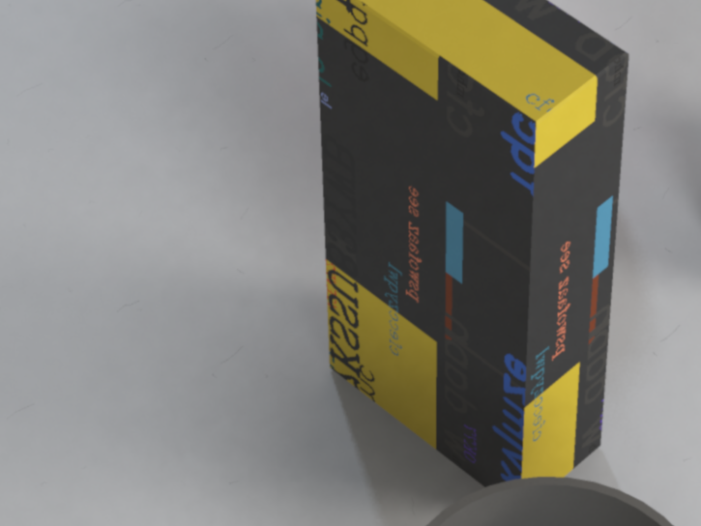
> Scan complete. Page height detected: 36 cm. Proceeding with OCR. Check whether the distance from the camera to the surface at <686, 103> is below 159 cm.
Yes
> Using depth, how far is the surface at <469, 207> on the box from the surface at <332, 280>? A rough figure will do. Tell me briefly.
About 10 cm.
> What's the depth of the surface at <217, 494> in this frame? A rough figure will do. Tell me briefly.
It's 100 cm away.
